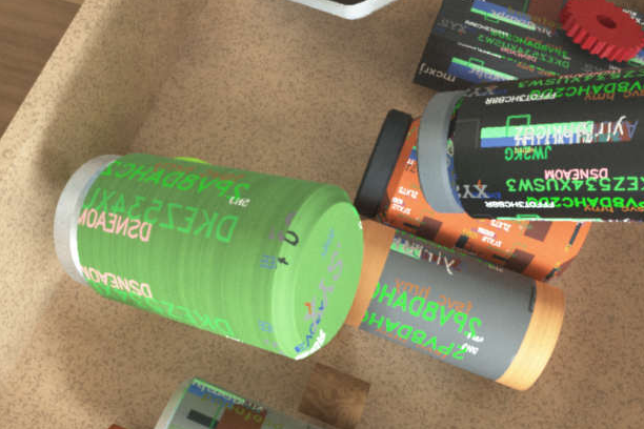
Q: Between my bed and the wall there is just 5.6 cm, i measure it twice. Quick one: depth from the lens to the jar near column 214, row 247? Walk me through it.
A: Real size ≈ 6.7 cm
Edge pixels: (183, 322), (232, 168)
Apparent size = √((232 − 183)² + (322 − 168)²) = 162 px
Focal length ≈ 680 px
Depth = focal length × real size ÷ apparent size = 680 × 6.7 ÷ 162 = 28.1 cm
